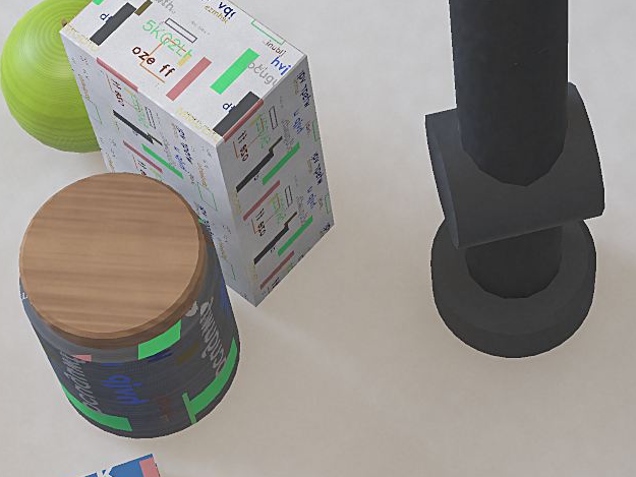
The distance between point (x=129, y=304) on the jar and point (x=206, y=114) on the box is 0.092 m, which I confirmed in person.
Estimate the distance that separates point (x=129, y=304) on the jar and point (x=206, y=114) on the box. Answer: 0.092 m
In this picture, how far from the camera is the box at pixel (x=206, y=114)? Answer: around 0.931 m
